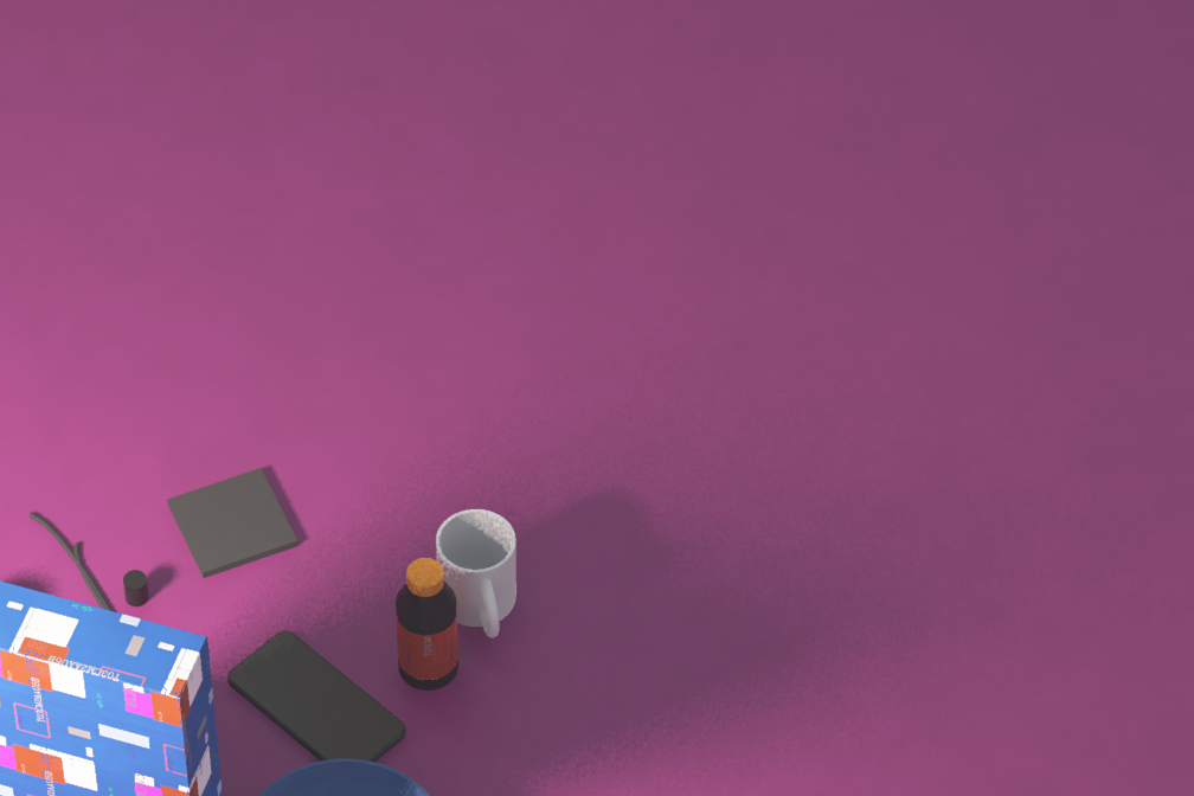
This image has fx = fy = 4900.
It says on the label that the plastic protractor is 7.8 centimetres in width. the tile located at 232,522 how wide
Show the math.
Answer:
Depth ≈ 416.4 cm
Edge pixels: (185, 538), (280, 506)
Size in pixels = √((280 − 185)² + (538 − 506)²) = 100 px
Actual size = depth × size in pixels / focal length = 416.4 × 100 / 4900 = 8.5 cm
